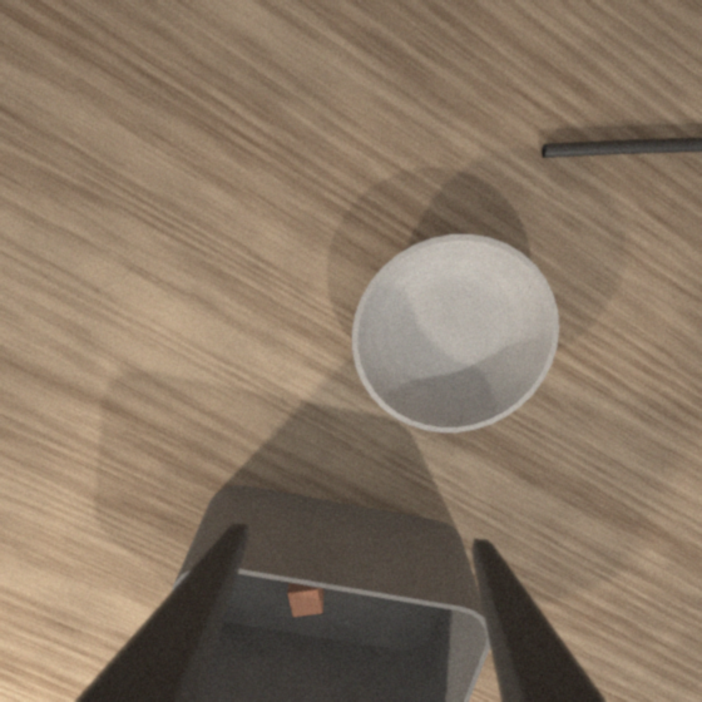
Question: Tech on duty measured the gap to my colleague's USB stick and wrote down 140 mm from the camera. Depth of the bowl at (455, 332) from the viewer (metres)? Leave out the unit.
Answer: 0.281

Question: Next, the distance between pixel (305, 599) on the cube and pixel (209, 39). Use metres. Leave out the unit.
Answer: 0.312

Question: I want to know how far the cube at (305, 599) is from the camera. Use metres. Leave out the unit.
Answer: 0.316

